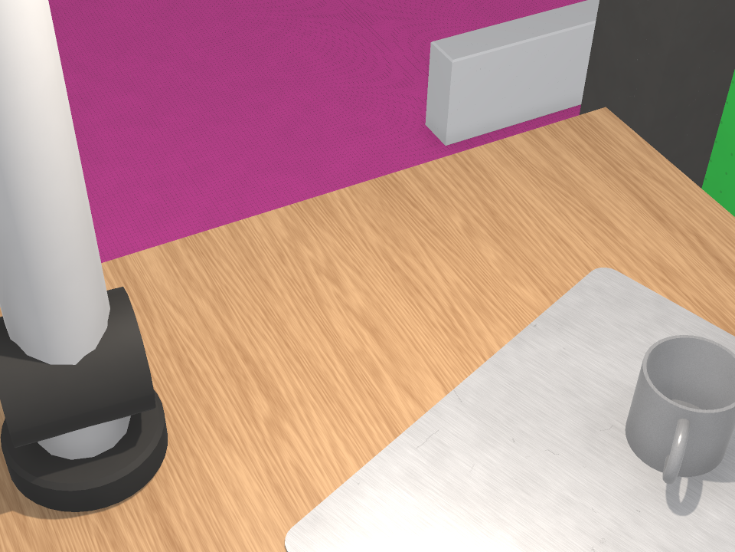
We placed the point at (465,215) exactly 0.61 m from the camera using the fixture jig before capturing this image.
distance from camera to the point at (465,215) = 0.61 m
